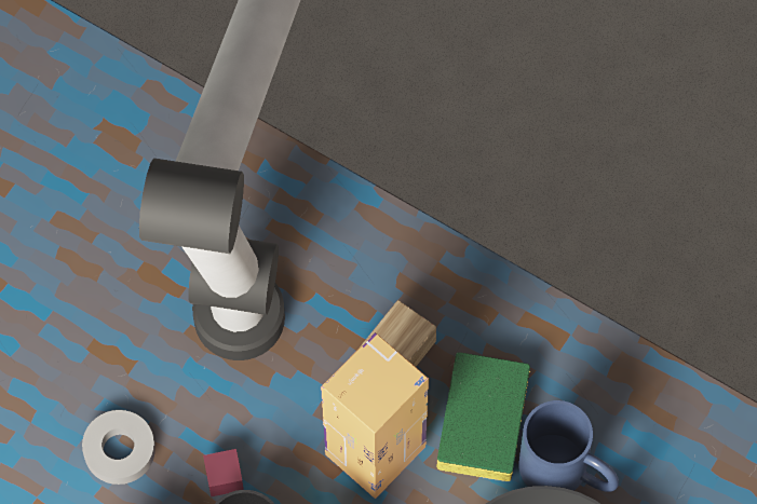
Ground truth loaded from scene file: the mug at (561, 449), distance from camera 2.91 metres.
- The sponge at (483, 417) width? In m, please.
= 0.07
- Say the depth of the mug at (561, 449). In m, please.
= 2.91
